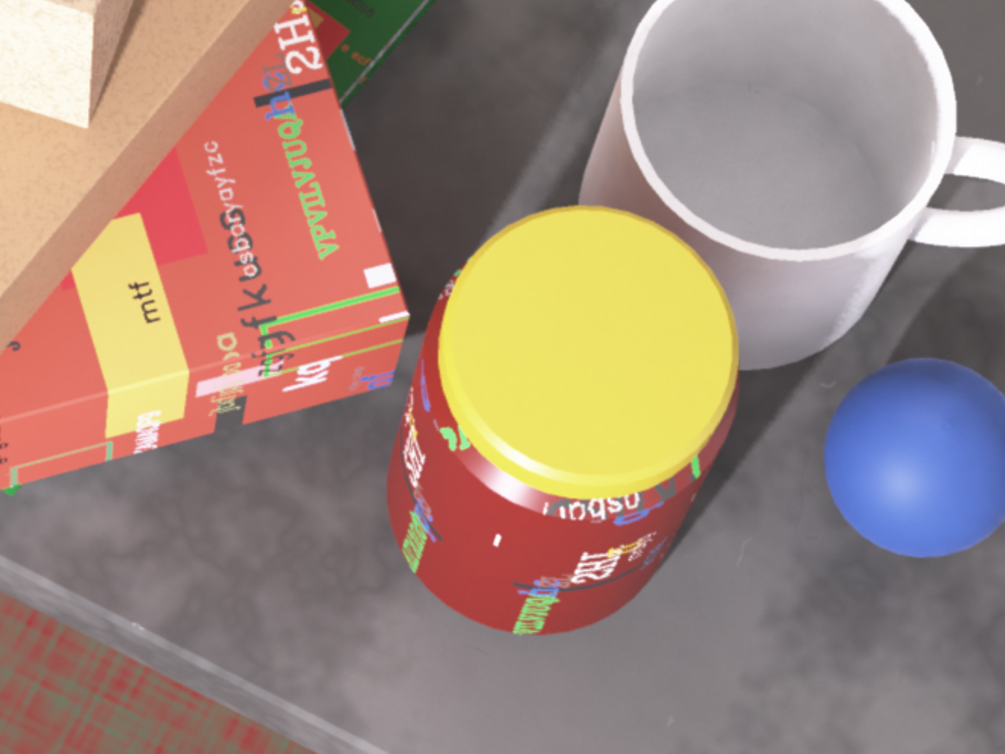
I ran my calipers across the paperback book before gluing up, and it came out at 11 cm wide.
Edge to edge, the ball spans 5.3 cm.
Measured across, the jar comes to 7.7 cm.
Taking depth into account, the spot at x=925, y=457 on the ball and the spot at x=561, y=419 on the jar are 13.6 cm apart.
